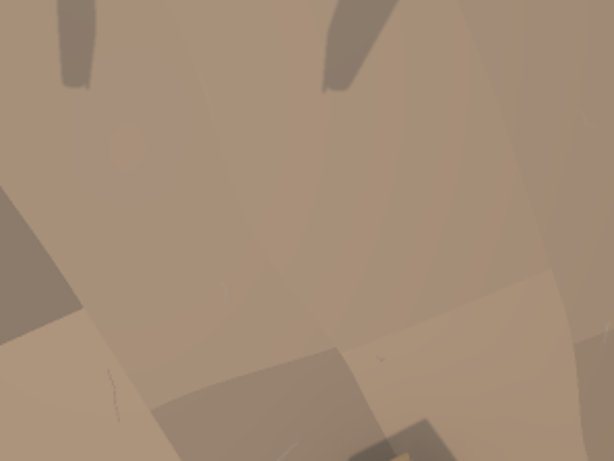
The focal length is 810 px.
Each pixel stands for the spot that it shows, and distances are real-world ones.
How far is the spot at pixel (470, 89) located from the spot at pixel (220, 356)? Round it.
Somewhere around 9 cm.
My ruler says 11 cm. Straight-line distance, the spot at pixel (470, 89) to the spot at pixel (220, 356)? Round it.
Using the given value, 11 cm.
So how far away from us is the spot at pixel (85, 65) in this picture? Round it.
The depth is 21 cm.
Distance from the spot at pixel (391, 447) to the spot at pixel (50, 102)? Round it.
Straight line: 16 cm.
